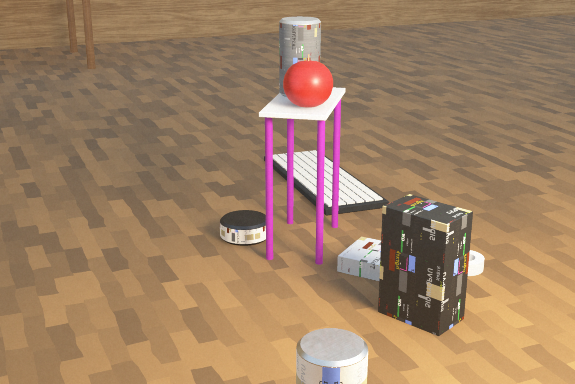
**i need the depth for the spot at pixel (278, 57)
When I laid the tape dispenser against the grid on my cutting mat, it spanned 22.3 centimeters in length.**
about 303.5 centimeters

